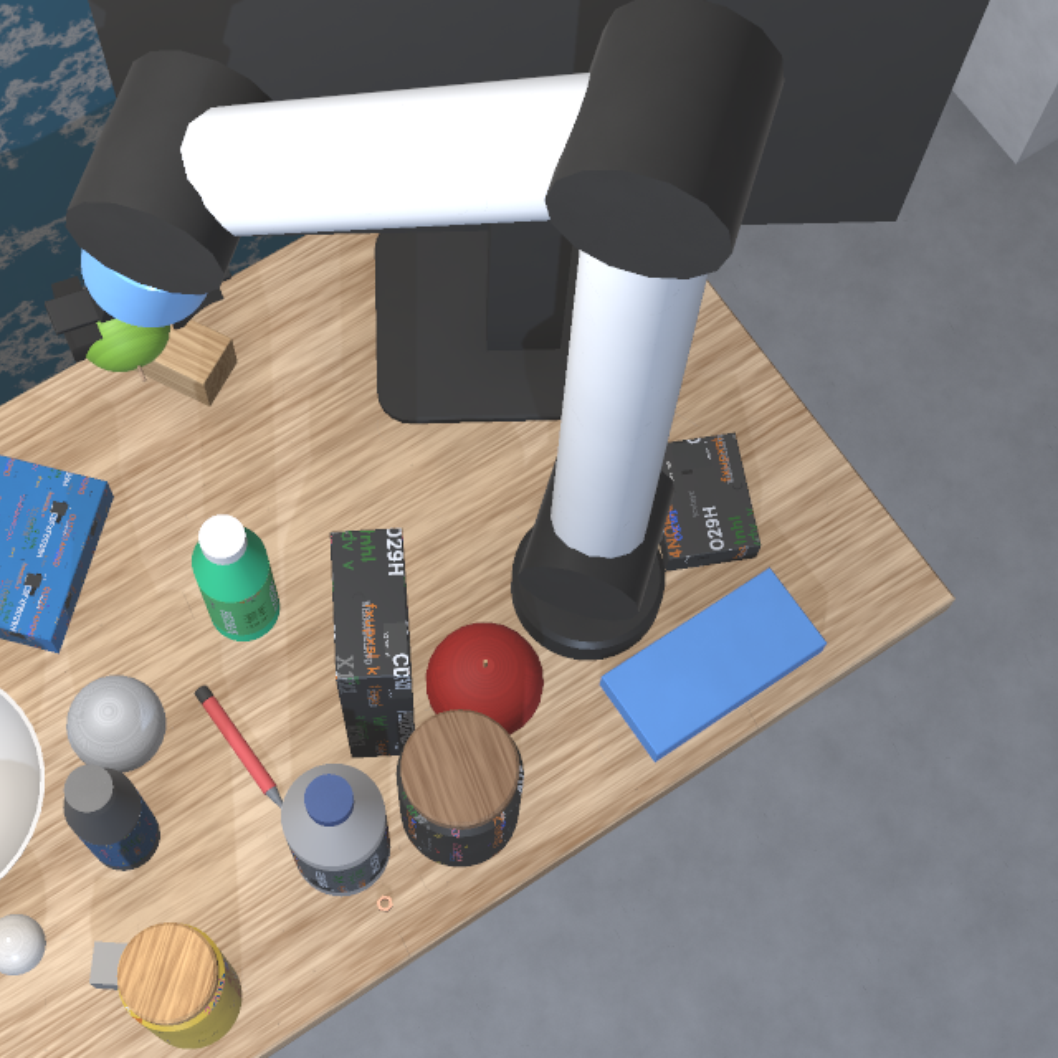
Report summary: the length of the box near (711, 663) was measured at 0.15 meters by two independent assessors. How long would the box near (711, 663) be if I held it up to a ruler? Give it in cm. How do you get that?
True size ≈ 15.0 cm (from the question)
There's nothing to calculate: the length is 15.0 cm.
